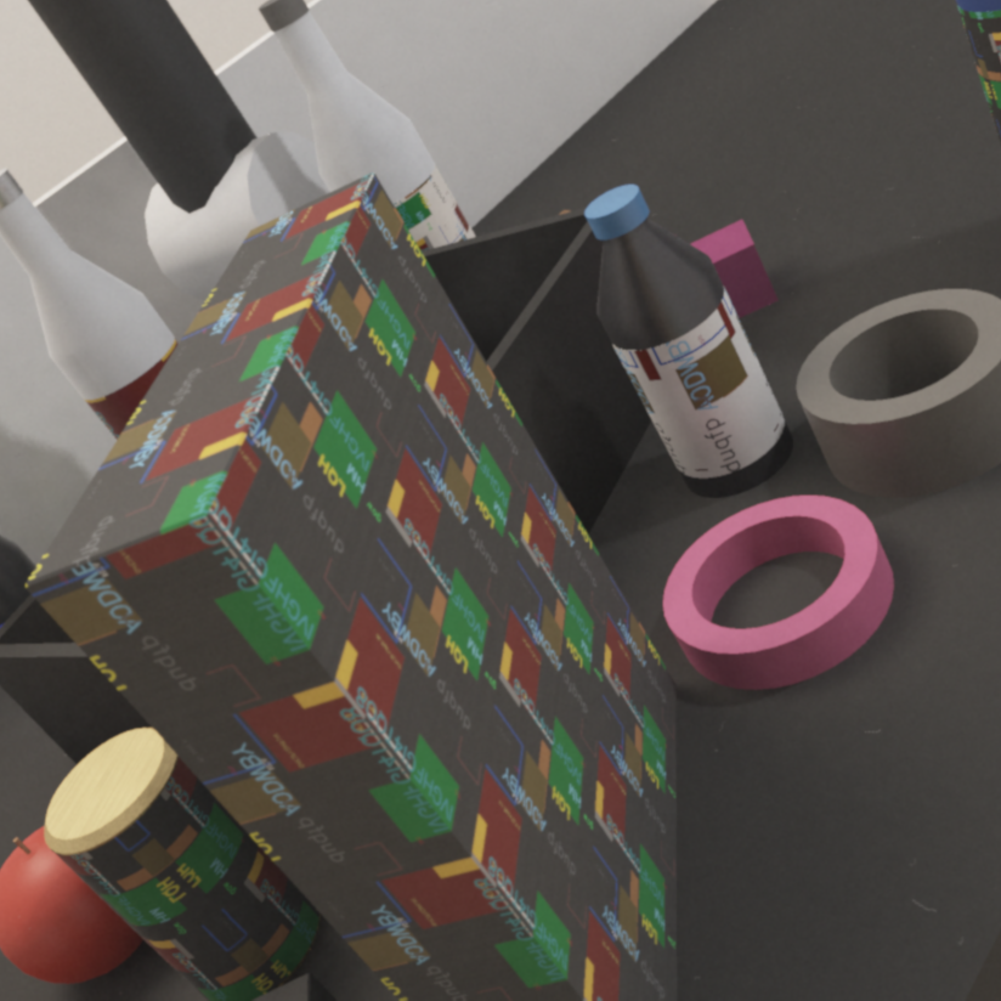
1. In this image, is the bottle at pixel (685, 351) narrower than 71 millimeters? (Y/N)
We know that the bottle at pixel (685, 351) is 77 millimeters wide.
N
